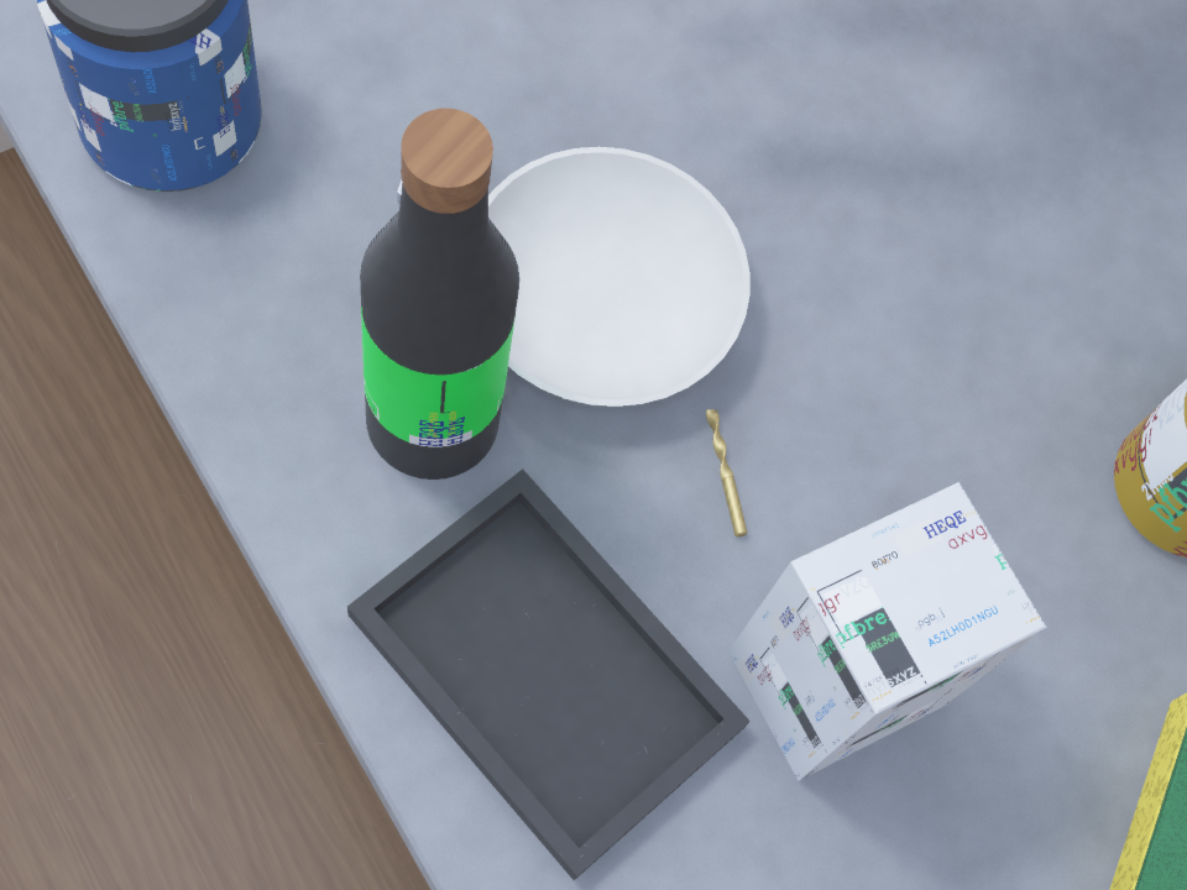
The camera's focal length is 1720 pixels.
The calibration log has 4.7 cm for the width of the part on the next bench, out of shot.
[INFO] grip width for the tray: 9.9 cm.
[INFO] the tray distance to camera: 73.5 cm.
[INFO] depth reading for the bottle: 62 cm.
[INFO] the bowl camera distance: 80.7 cm.
